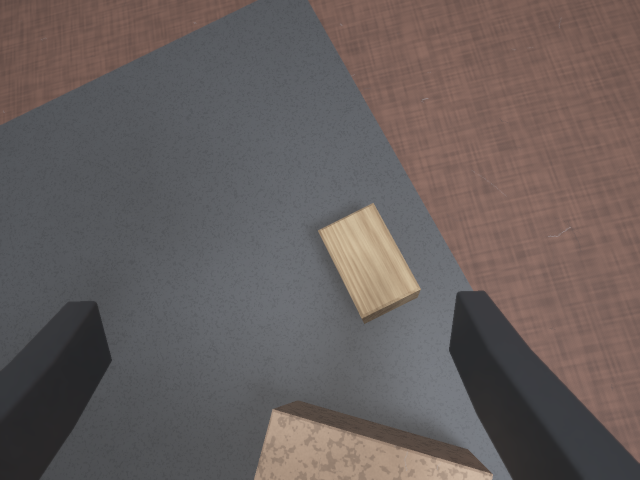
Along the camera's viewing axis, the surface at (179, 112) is 11.6 inches out.
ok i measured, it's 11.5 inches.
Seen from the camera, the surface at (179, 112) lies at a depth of 11.5 inches.
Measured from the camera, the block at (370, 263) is 8.7 inches away.
